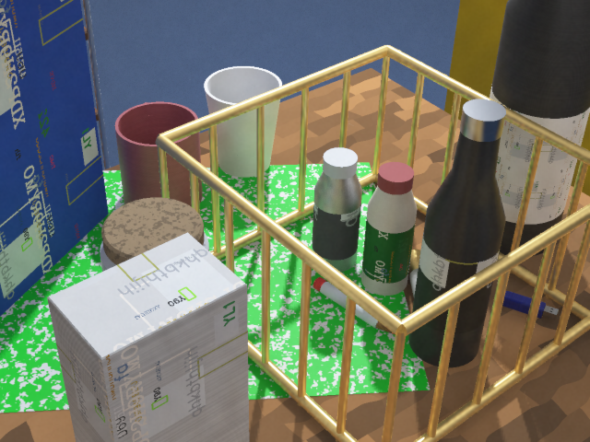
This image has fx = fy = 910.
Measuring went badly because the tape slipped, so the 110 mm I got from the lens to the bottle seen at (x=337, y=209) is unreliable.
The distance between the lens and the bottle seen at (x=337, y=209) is 801 mm.
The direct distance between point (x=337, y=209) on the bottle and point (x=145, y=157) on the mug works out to 194 mm.
